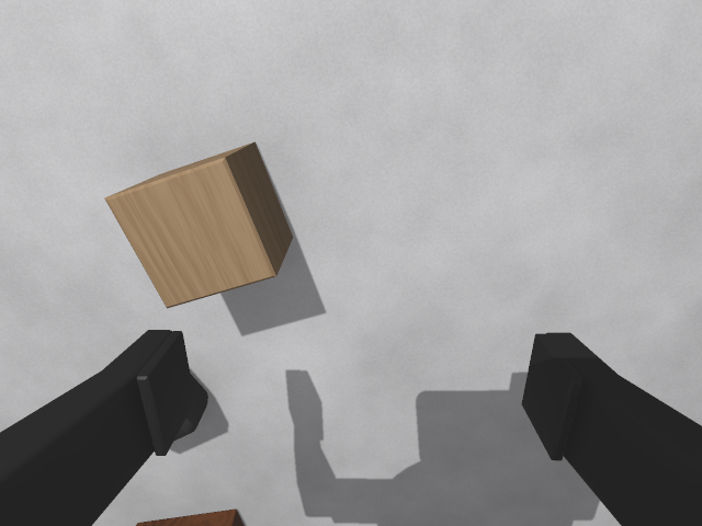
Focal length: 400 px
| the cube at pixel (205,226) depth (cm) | 11 |
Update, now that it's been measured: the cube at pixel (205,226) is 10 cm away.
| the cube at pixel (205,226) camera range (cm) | 10 |
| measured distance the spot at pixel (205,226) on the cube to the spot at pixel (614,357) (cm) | 15 |
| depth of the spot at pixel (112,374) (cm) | 7 |
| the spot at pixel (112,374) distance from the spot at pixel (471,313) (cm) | 11 |
